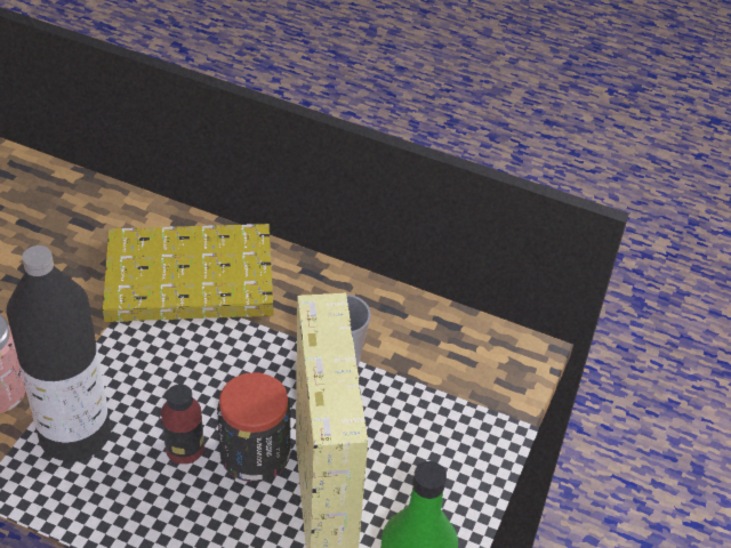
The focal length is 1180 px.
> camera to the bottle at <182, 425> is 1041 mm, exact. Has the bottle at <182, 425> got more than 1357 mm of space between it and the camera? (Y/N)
N
